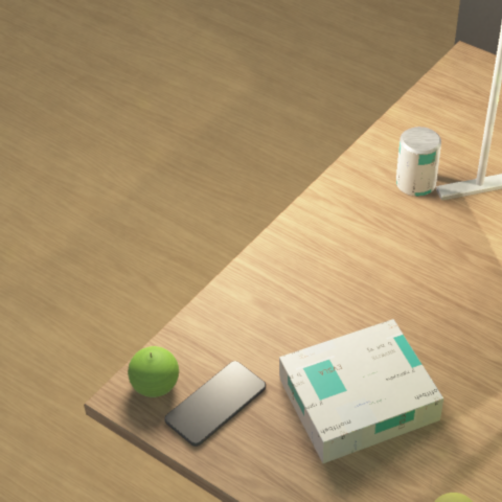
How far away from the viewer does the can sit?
1.89 meters.
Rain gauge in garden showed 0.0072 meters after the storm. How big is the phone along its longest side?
0.15 meters.
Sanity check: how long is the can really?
0.13 meters.
